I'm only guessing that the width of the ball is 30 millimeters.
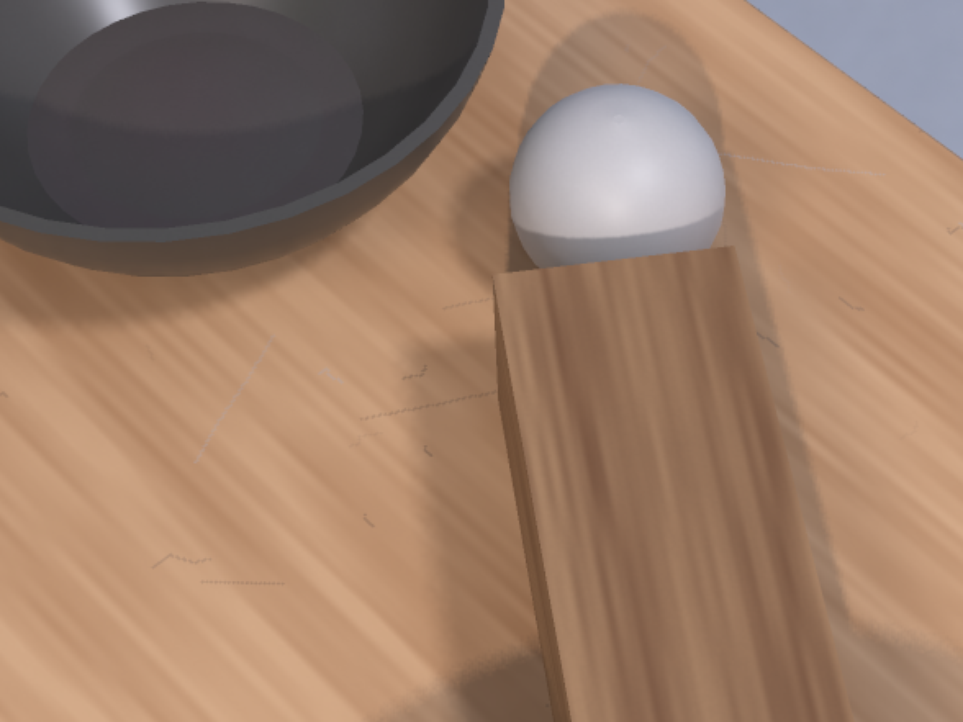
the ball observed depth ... 419 millimeters
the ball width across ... 38 millimeters
